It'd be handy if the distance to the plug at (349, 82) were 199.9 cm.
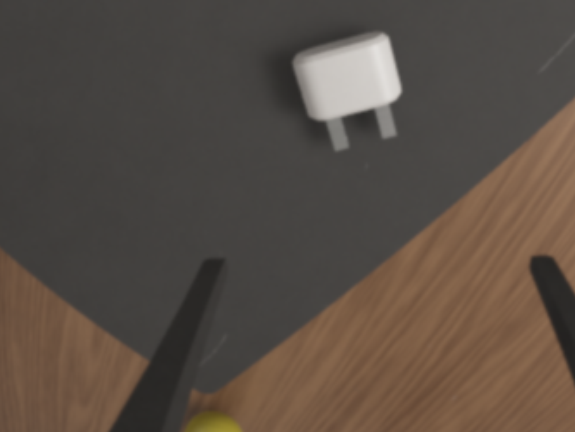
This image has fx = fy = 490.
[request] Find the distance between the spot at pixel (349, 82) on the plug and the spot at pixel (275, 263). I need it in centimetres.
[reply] 11.5 cm.
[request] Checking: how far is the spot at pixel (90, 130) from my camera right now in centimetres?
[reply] 24 cm.
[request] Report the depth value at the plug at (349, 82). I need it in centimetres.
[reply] 19.2 cm.
